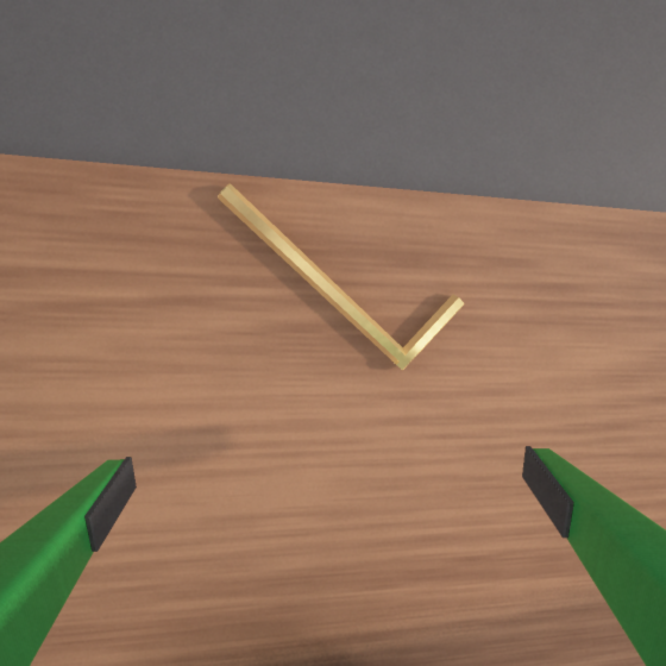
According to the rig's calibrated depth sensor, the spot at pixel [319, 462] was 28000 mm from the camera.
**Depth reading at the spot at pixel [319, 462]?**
Roughly 135 mm. The 28000 mm figure must have the wrong number or unit.

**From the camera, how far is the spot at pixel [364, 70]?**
Its depth is about 117 mm.

